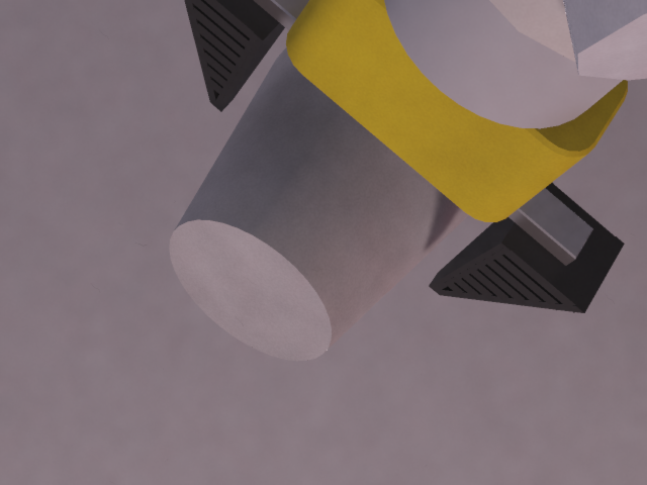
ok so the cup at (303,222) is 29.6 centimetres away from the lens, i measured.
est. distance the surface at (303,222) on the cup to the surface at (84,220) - 69.6 centimetres.
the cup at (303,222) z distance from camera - 29.6 centimetres.
